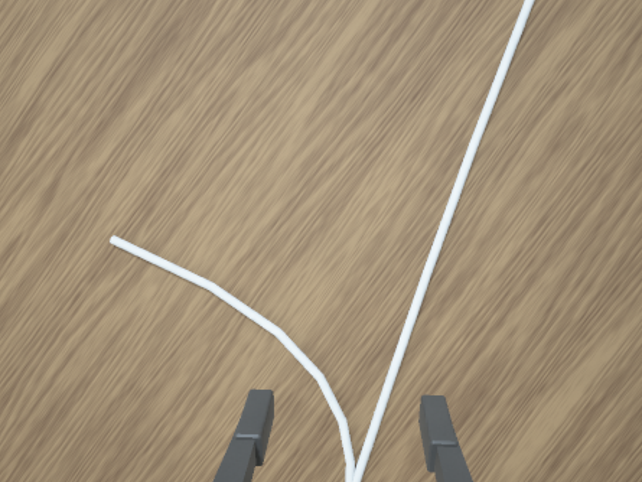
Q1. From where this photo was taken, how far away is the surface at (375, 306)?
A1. 281 millimetres

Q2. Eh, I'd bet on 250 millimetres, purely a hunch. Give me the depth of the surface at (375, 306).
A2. 281 millimetres

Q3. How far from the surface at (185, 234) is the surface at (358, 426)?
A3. 151 millimetres

